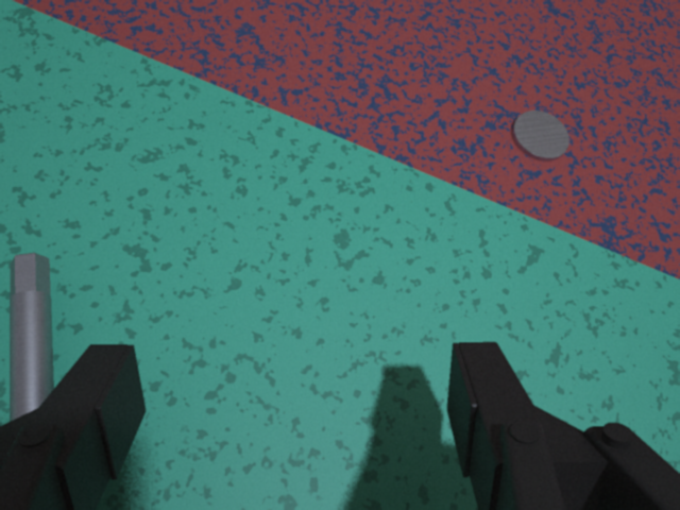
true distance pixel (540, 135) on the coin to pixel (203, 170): 4.3 inches
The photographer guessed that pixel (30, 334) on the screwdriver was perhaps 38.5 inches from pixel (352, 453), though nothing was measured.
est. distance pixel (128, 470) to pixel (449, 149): 5.1 inches
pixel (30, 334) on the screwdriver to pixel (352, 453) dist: 3.1 inches
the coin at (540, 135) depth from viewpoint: 7.7 inches
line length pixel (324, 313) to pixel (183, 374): 1.5 inches
